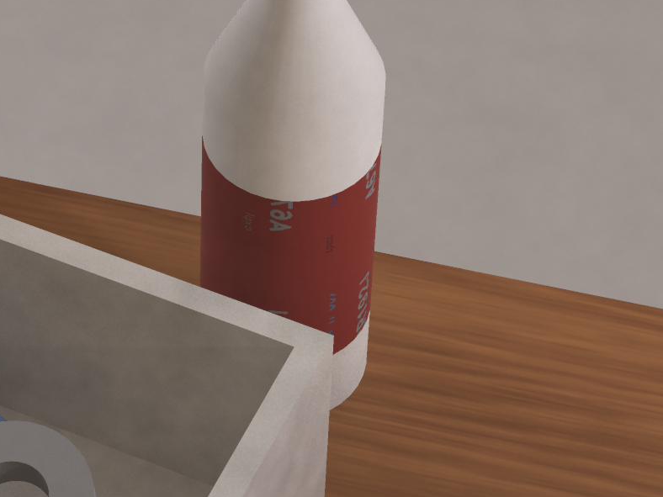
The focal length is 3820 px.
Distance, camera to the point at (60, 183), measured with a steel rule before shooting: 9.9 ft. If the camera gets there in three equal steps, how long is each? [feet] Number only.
3.3
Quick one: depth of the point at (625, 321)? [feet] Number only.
5.7
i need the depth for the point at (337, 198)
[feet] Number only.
5.2
